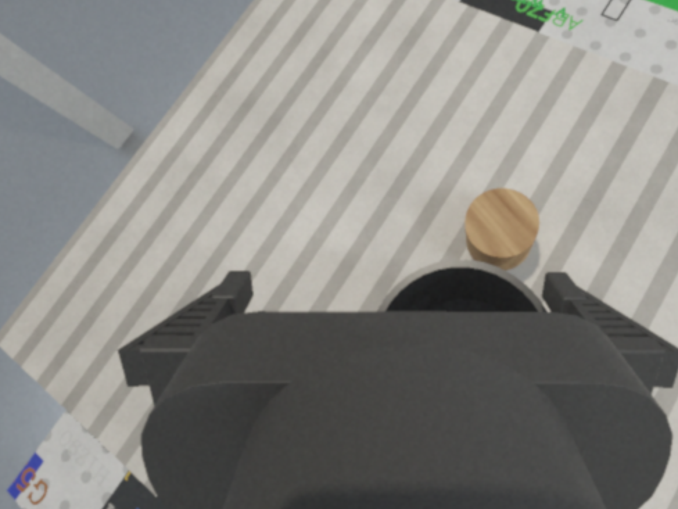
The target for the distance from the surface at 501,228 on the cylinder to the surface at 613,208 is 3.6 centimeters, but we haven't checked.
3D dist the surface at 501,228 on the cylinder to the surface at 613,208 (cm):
7.9
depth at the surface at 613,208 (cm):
25.2
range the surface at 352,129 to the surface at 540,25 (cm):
14.7
